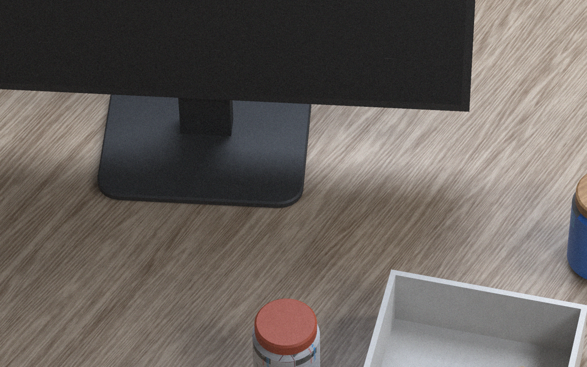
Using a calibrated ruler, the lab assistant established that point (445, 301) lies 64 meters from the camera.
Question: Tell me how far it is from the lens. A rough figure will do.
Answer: 64 meters can't be right. It looks like about 2.8 meters.

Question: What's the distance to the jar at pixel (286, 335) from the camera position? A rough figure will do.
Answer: 2.7 meters

